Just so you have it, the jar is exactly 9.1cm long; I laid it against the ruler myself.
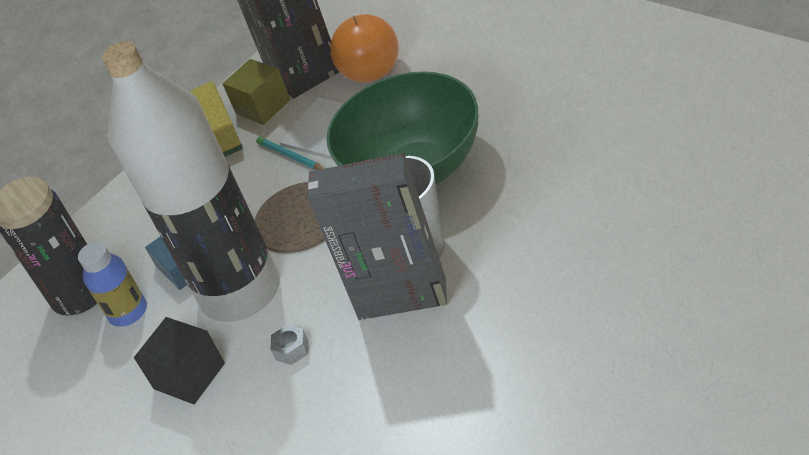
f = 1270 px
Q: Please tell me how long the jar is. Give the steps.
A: True span ≈ 9.1 cm (your figure)
There's nothing to calculate: the length is 9.1 cm.
